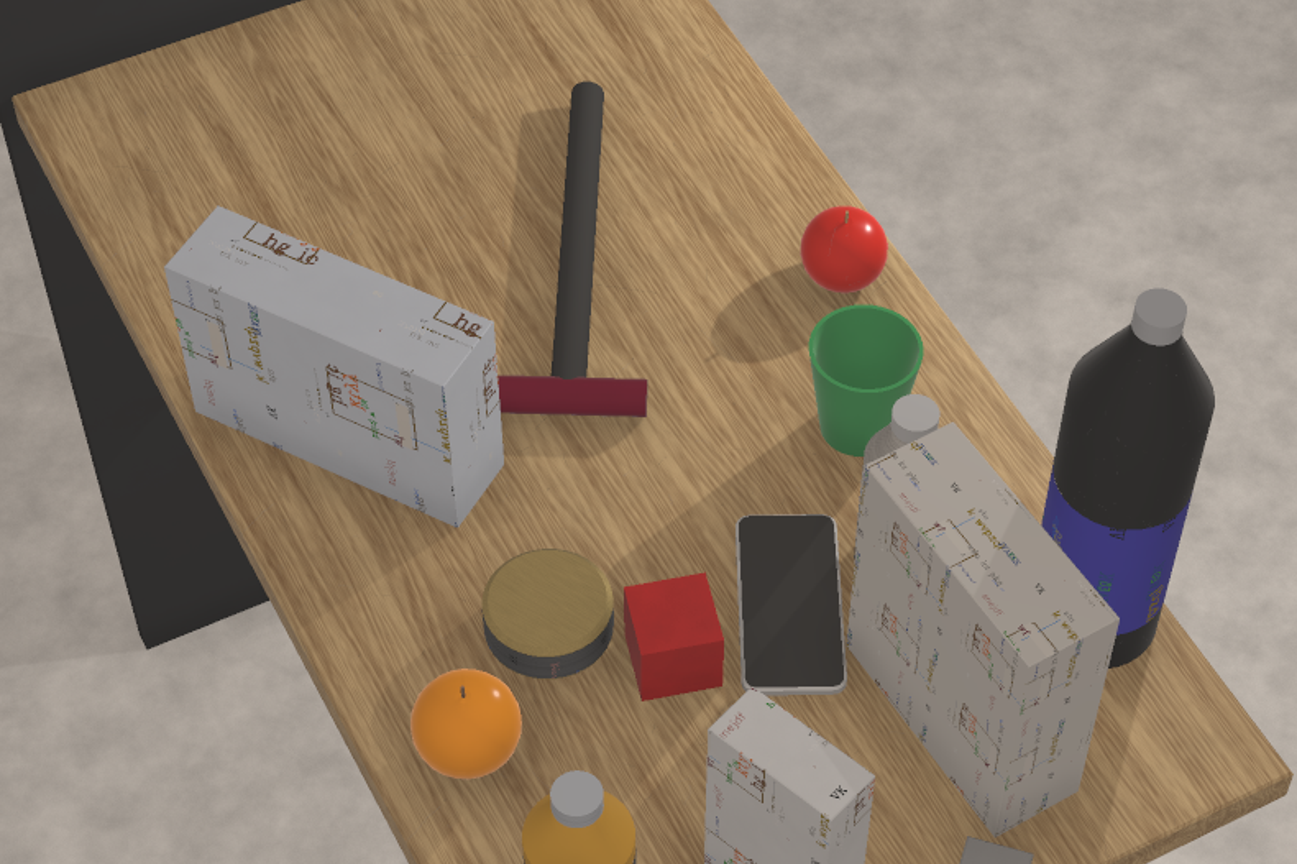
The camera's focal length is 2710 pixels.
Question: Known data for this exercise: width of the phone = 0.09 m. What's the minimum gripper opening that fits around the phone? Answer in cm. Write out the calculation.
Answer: Real span ≈ 9.0 cm (given)
Answer: 9.0 cm
